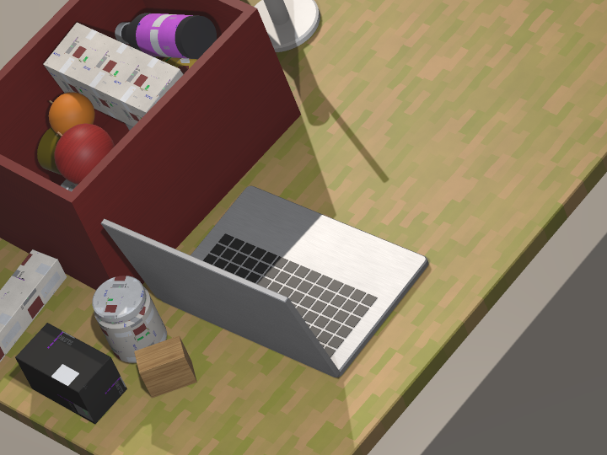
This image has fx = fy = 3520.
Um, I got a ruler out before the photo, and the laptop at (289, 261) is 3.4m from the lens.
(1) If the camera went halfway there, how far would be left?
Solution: 1.7m
